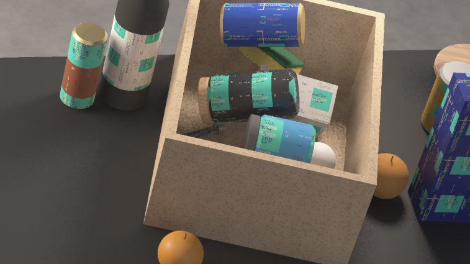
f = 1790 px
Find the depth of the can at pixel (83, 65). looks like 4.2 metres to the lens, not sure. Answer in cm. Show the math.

True size ≈ 5.1 cm
Edges: (66, 62), (100, 69)
Size in pixels = √((100 − 66)² + (69 − 62)²) = 35 px
Depth = focal length × true size ÷ size in pixels = 1790 × 5.1 ÷ 35 = 260.8 cm
